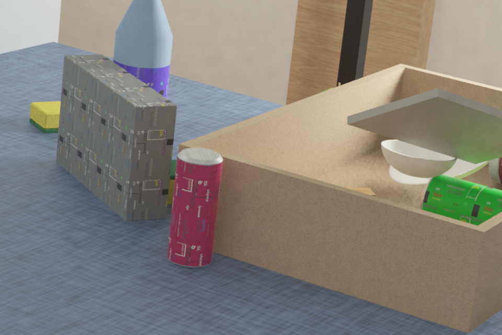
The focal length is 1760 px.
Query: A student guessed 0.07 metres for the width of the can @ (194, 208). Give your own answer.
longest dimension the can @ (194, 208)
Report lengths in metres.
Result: 0.14 metres
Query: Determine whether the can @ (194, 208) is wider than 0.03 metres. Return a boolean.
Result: True
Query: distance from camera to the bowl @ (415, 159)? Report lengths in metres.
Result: 2.22 metres
